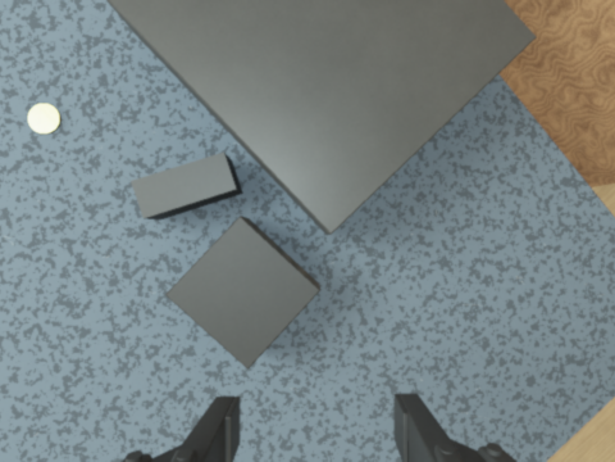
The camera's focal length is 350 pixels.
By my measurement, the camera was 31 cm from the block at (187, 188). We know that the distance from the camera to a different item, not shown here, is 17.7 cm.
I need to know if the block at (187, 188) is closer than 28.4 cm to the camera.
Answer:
No
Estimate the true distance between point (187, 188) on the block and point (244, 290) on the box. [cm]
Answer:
10
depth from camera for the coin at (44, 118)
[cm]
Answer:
34.2
